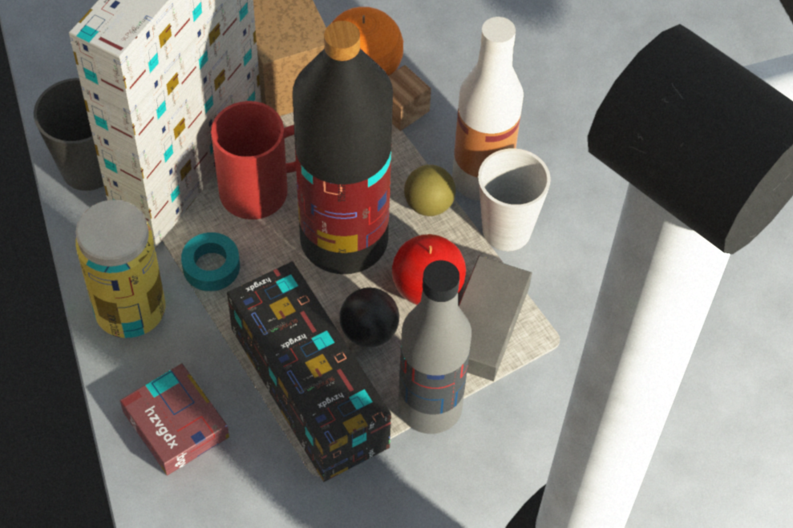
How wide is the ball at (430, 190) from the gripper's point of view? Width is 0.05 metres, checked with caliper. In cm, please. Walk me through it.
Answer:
Physical span ≈ 5.0 cm (your figure)
There's nothing to calculate: the width is 5.0 cm.
